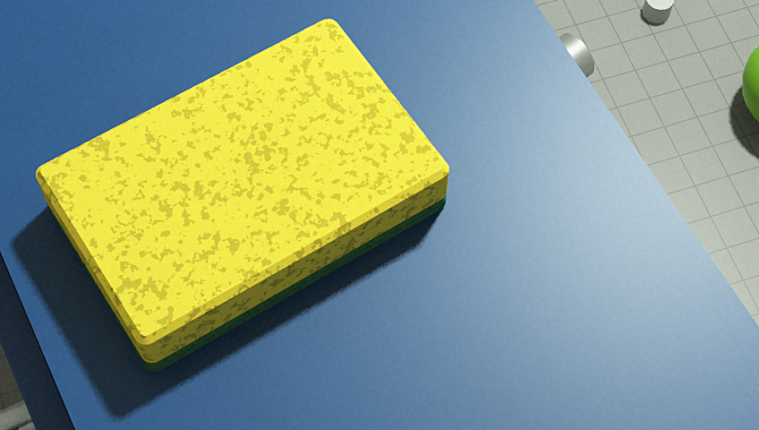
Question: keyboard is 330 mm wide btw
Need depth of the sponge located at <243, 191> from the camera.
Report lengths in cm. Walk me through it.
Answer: Real size: about 11.4 cm
Endpoints: (89, 274), (395, 98)
Apparent size = sqrt((395 - 89)^2 + (274 - 98)^2) = 353 px
Focal length: about 1400 px
Depth = focal length * real size / apparent size = 1400 * 11.4 / 353 = 45.2 cm
